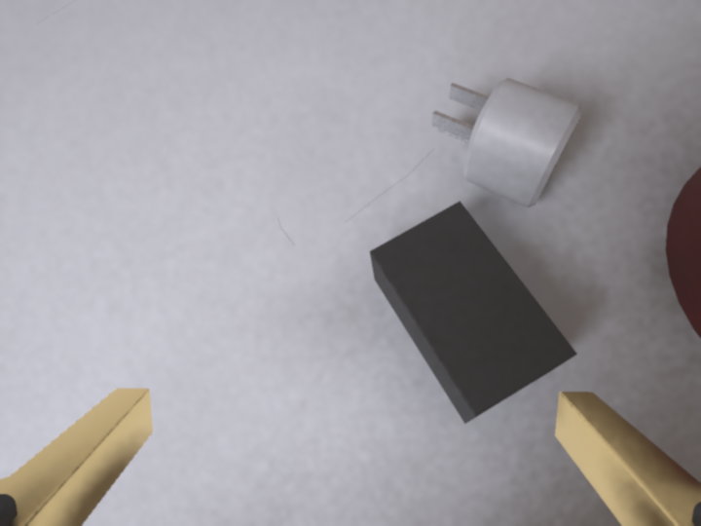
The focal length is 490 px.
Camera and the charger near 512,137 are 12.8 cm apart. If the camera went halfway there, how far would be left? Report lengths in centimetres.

6.4 cm

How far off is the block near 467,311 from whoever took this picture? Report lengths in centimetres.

12 cm

